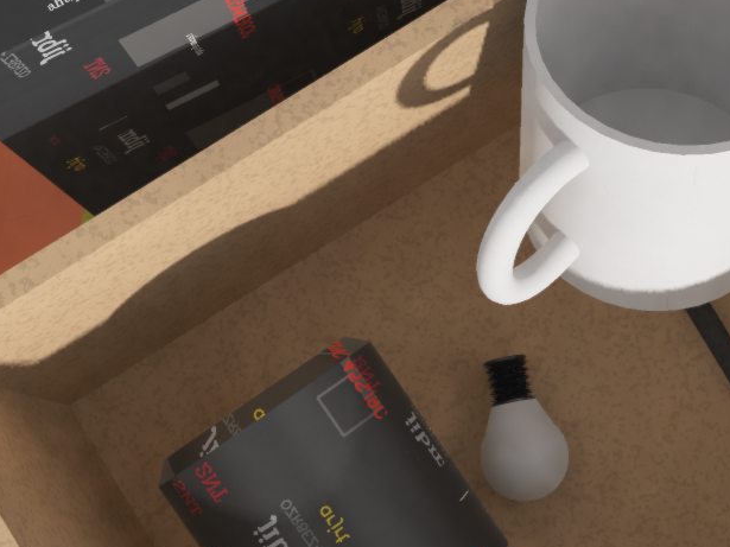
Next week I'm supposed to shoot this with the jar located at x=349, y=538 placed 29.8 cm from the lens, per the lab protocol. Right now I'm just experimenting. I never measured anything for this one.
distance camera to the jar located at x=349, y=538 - 44 cm
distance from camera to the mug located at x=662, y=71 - 48.2 cm
